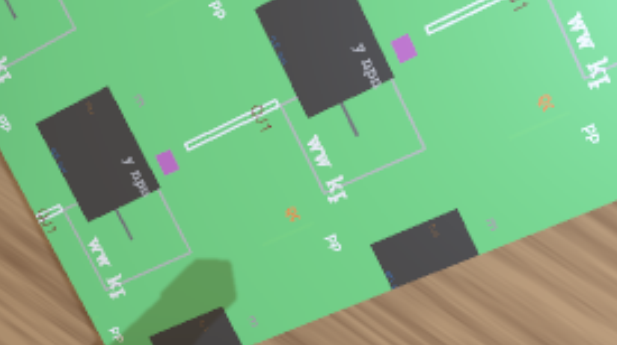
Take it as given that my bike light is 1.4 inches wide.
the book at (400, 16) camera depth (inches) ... 8.7
